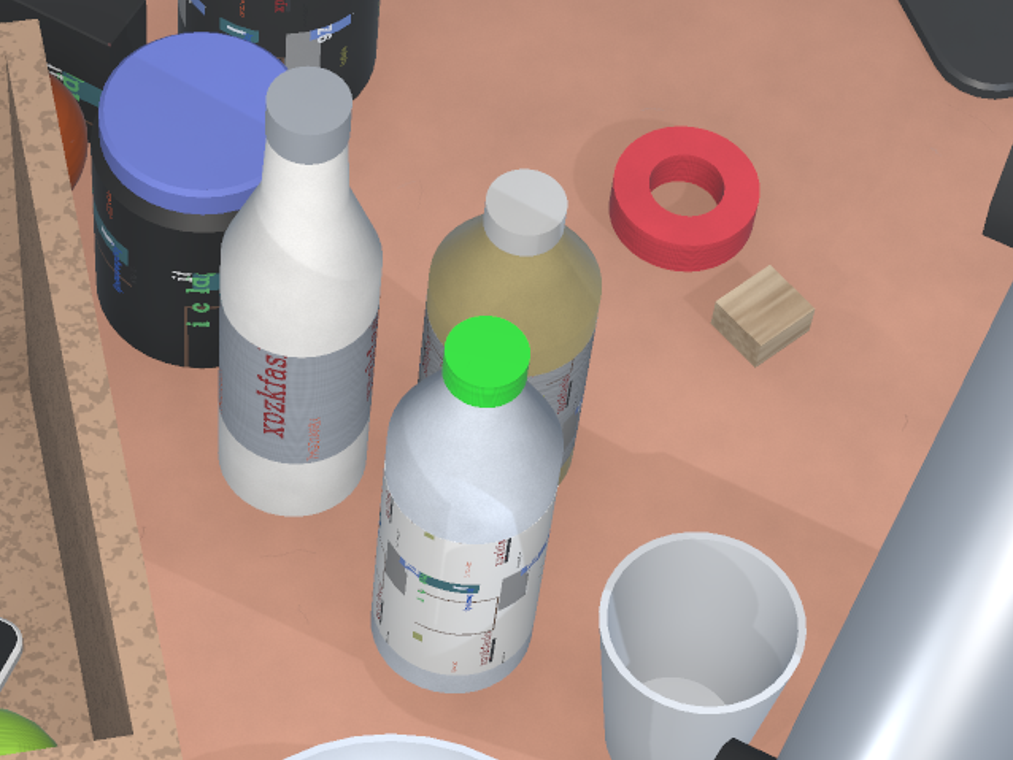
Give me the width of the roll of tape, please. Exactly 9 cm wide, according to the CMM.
9 cm wide.
